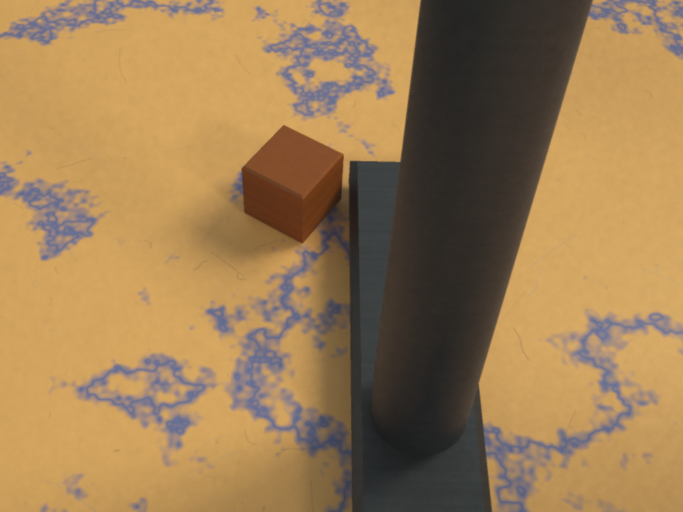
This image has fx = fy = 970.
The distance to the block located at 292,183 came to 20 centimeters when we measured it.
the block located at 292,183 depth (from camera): 20 centimeters.
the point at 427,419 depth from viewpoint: 16 centimeters.
